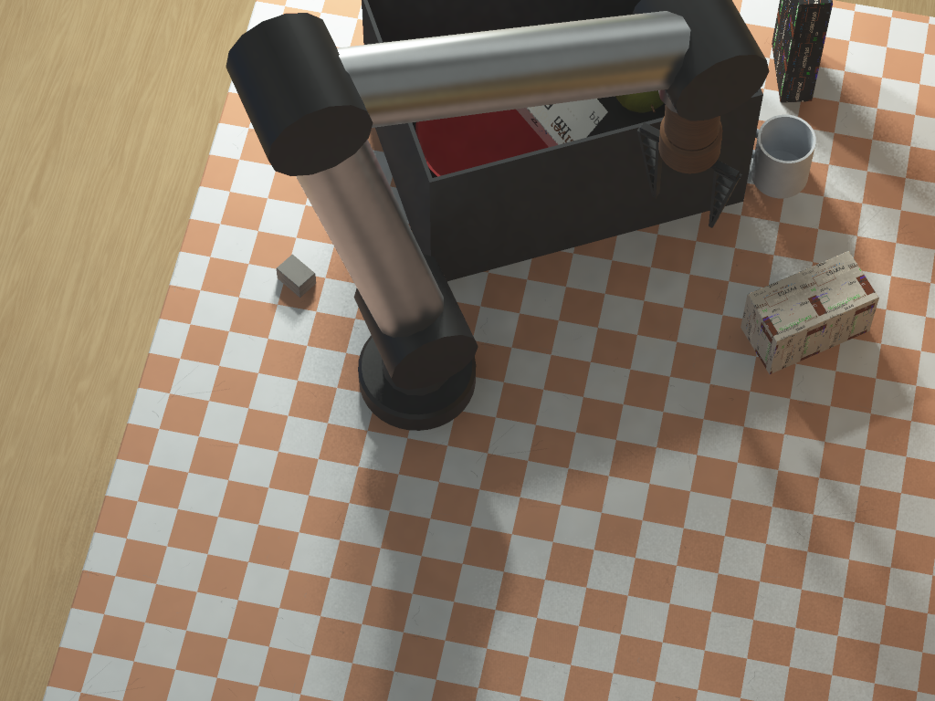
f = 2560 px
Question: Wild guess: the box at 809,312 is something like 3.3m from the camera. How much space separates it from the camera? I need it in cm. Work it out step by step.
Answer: Real size ≈ 14.8 cm
Edge pixels: (748, 338), (870, 285)
Apparent size = sqrt((870 - 748)^2 + (338 - 285)^2) = 133 px
Distance from the camera = focal length * real size / apparent size = 2560 * 14.8 / 133 = 284.9 cm
